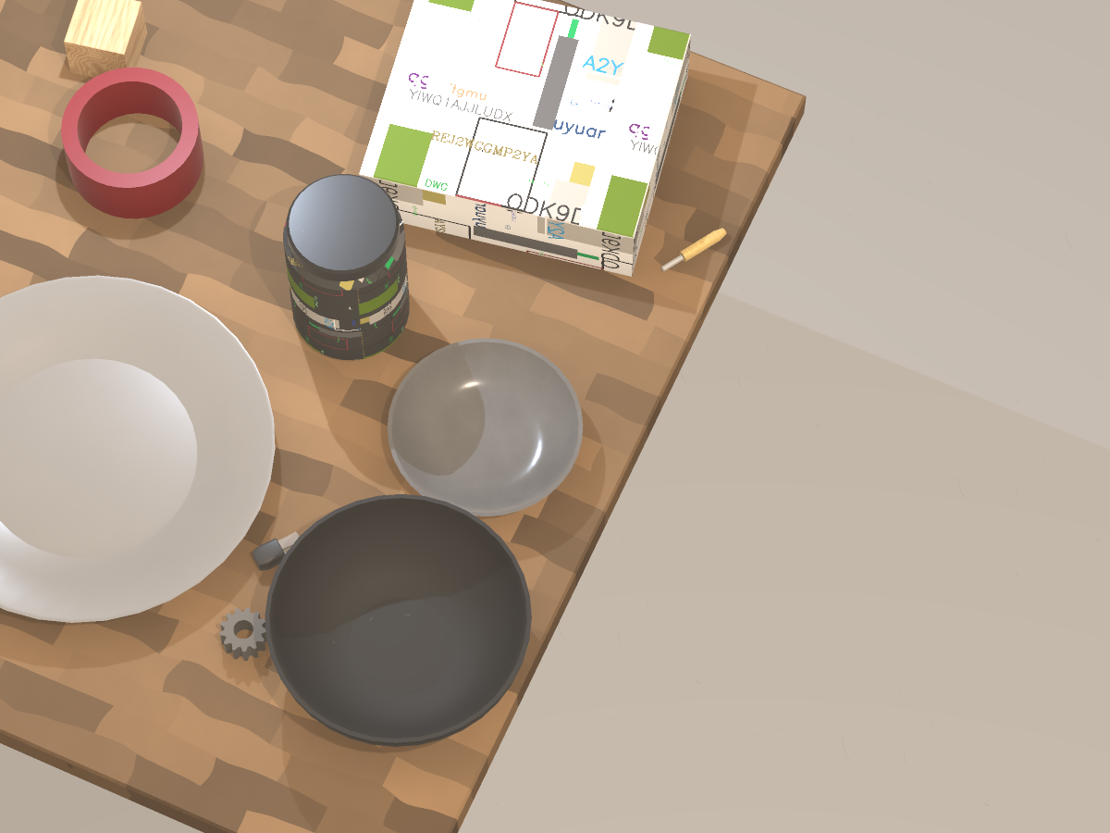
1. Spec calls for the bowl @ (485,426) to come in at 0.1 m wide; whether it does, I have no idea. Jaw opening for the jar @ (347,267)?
Just about 0.08 m.
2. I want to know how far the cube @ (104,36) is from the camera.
2.75 m or so.
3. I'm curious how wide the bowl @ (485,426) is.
Looks like 0.14 m.
